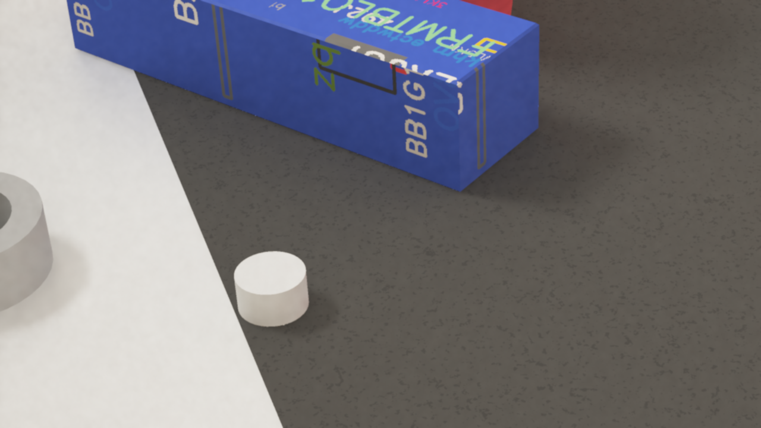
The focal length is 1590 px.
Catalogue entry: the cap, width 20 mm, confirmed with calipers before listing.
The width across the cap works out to 20 mm.
